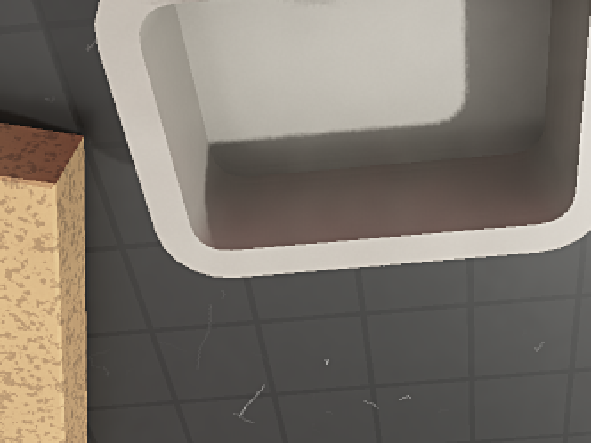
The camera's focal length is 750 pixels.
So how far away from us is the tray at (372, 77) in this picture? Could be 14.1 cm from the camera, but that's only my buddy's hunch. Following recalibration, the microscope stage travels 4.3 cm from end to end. ~17.8 cm
